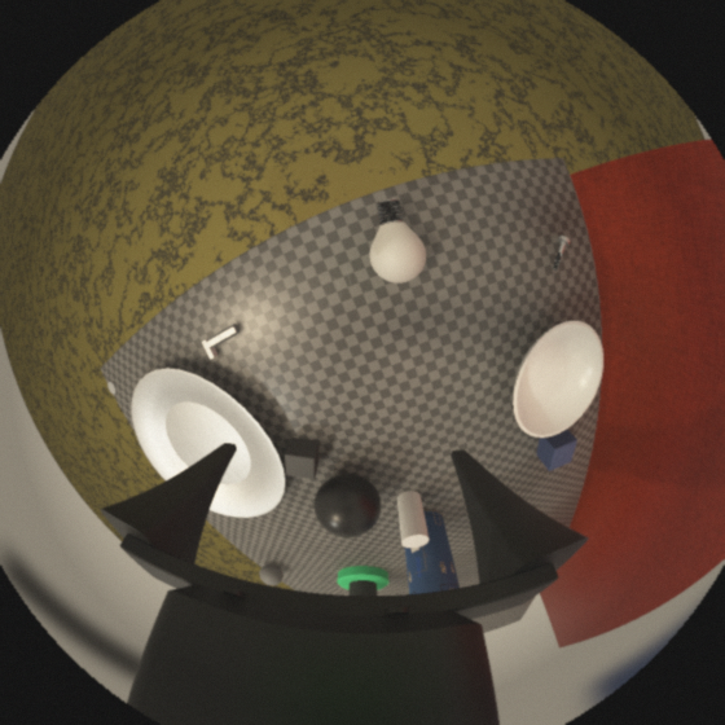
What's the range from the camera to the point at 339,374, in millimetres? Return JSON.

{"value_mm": 216}

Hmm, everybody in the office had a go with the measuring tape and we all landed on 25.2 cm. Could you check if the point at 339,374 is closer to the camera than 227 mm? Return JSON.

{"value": false}

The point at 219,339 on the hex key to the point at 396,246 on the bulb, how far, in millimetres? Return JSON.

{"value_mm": 188}

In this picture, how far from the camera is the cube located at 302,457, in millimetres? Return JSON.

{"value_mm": 250}

